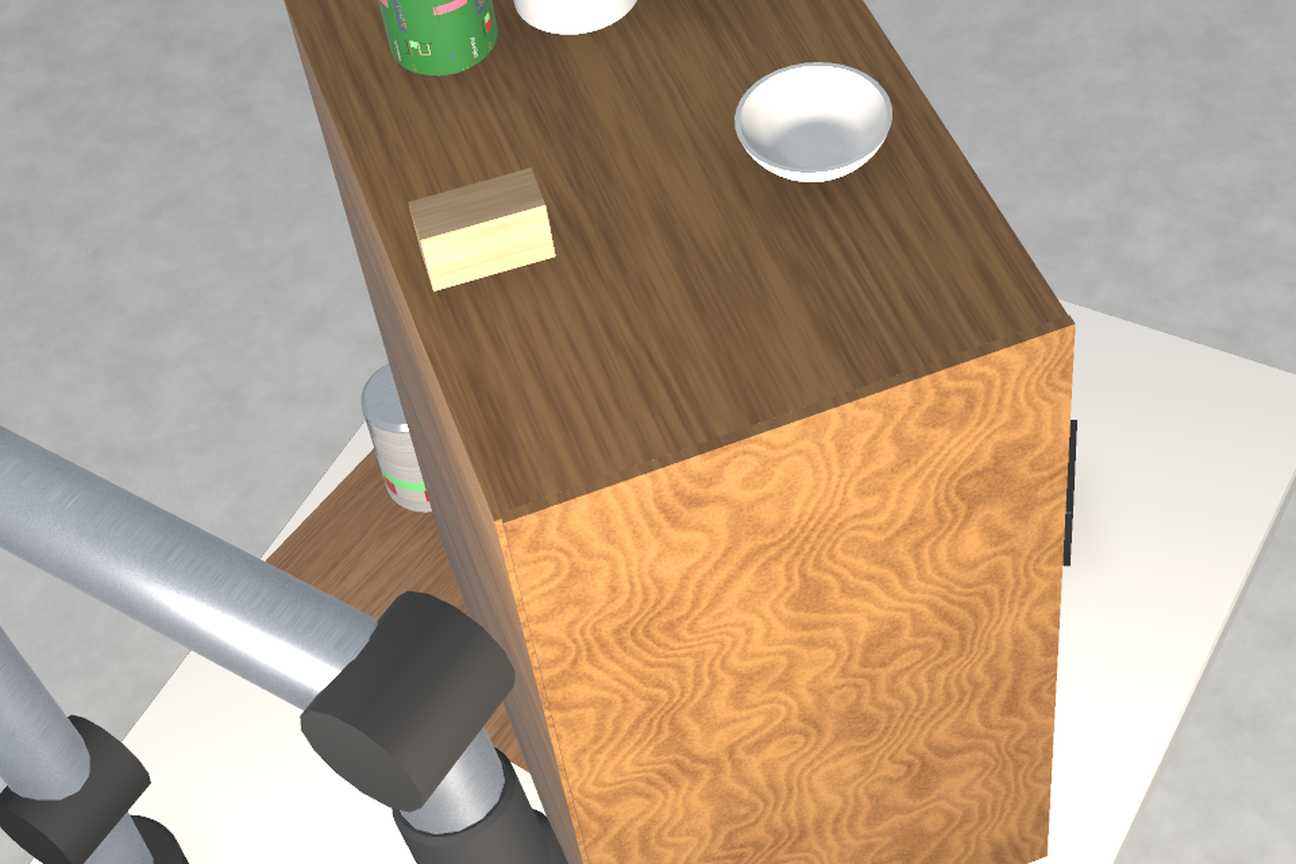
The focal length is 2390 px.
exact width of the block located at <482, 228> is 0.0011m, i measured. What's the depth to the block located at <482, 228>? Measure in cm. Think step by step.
0.0011m can't be right, so I'll go by the picture.
Real span ~ 4.8 cm
Edge pixels: (471, 185), (495, 272)
Span in pixels = sqrt((495 - 471)**2 + (272 - 185)**2) = 90 px
Depth = focal length * real span / span in pixels = 2390 * 4.8 / 90 = 127.5 cm
